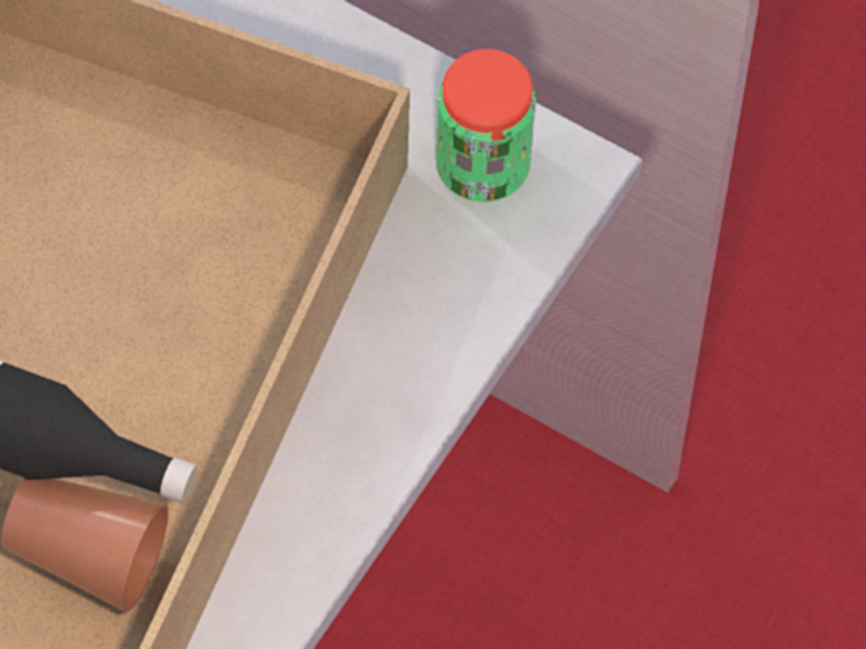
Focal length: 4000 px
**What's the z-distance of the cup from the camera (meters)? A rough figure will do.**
3 m.

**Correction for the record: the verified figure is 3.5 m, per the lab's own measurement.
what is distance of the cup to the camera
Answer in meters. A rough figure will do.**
3.5 m.

